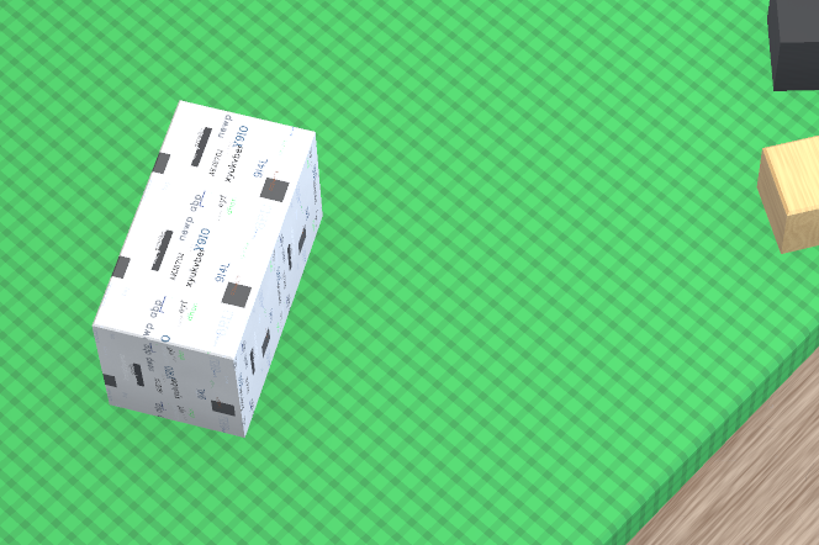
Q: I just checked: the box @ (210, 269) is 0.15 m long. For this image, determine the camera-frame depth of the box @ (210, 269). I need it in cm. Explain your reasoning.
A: True size = 15.0 cm (your figure)
Edge pixels: (156, 415), (260, 120)
Size in the image = sqrt((260 - 156)**2 + (415 - 120)**2) = 313 px
Focal length ~ 3150 px
Distance = focal length * true size / size in the image = 3150 * 15.0 / 313 = 151.0 cm
